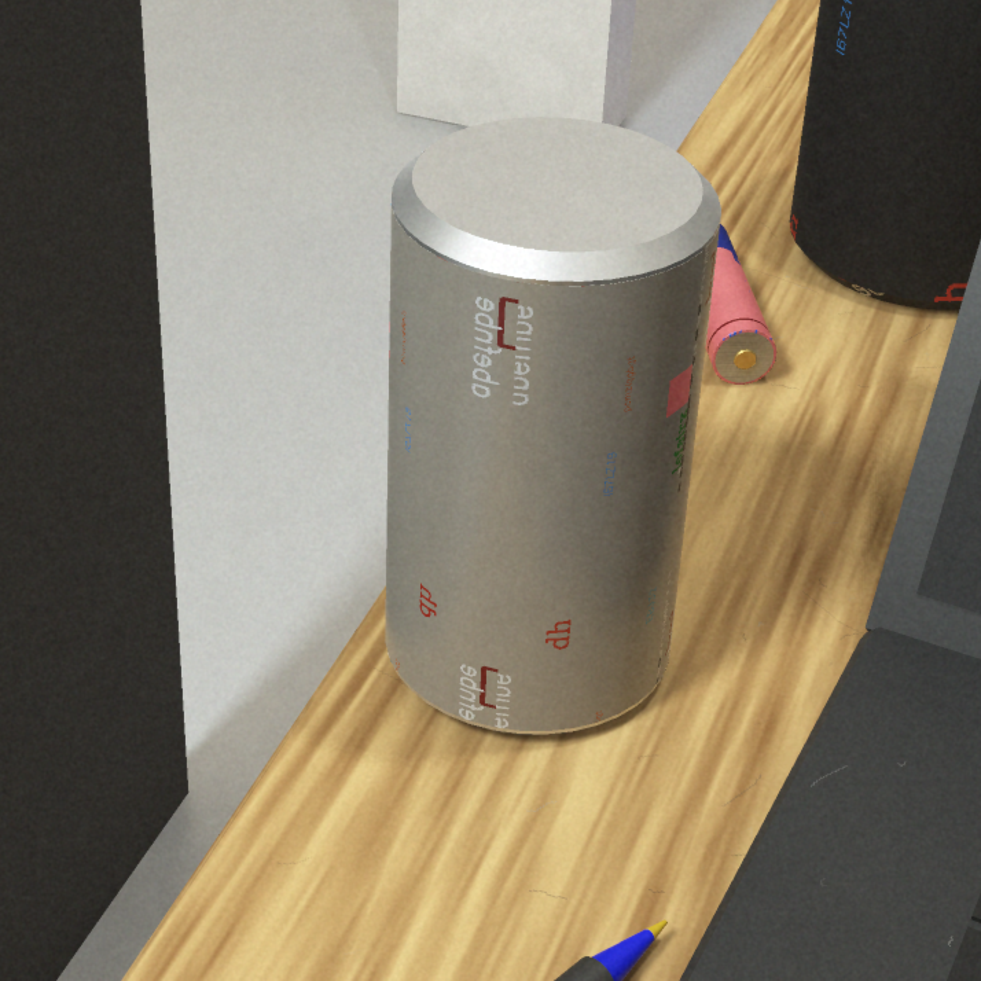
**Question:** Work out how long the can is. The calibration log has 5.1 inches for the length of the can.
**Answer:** 5.1 inches

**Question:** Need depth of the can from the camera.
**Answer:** 15.5 inches

